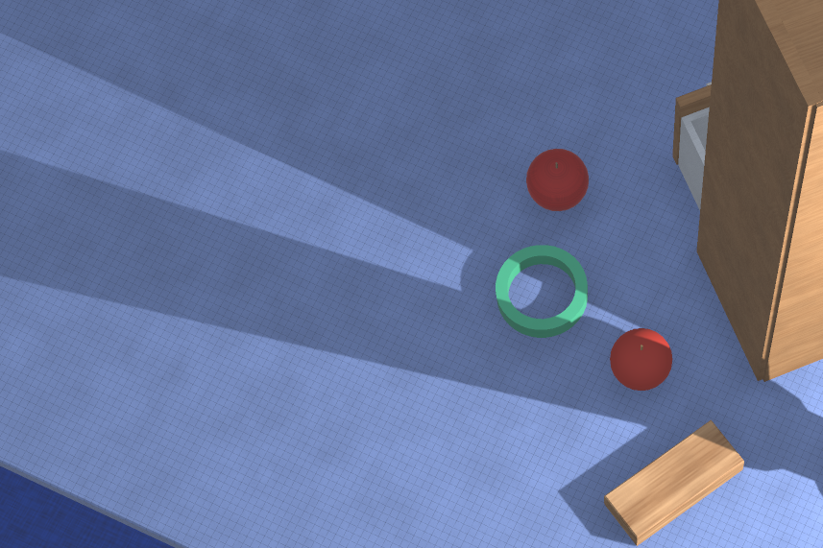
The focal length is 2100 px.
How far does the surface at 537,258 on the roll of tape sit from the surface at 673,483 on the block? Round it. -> 0.3 m
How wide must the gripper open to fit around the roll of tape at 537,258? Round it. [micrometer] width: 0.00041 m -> About 0.1 m, going by the photo. Is 0.00041 m a typo?
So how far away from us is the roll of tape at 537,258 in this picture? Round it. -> 2.3 m
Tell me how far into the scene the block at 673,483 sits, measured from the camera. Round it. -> 2.2 m
